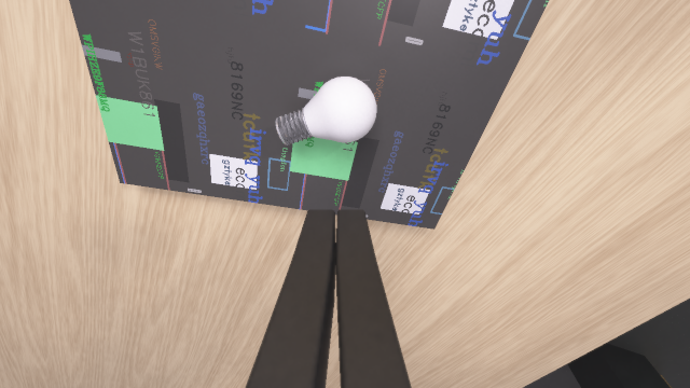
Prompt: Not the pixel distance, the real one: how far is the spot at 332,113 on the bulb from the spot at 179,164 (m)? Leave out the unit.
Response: 0.098

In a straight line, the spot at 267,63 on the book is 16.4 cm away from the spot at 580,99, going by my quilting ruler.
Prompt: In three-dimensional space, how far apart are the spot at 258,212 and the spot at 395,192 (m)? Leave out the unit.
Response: 0.094

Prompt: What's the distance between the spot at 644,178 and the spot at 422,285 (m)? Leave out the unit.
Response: 0.164

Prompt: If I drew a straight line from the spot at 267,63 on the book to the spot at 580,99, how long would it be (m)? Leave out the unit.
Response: 0.164

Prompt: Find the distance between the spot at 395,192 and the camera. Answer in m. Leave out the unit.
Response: 0.178

